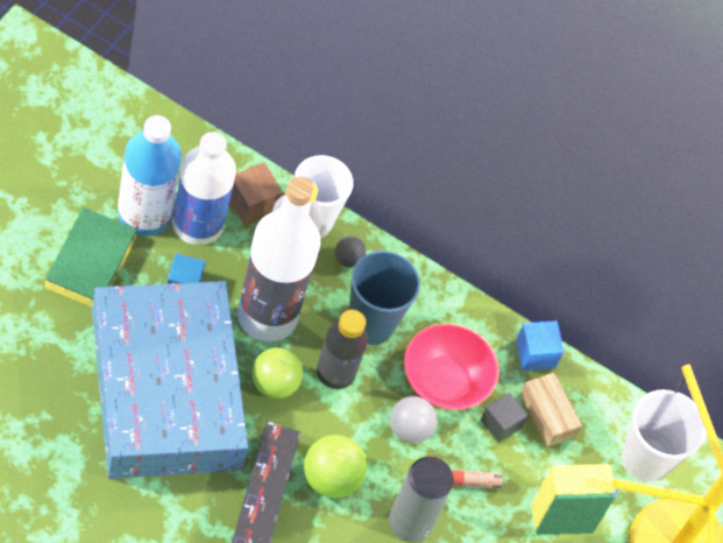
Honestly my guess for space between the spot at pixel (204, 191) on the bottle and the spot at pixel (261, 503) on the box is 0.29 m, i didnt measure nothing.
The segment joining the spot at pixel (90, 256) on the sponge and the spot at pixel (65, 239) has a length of 0.04 m.
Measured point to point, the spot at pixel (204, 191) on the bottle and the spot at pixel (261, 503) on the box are 0.38 m apart.
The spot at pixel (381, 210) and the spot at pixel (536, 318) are 0.29 m apart.
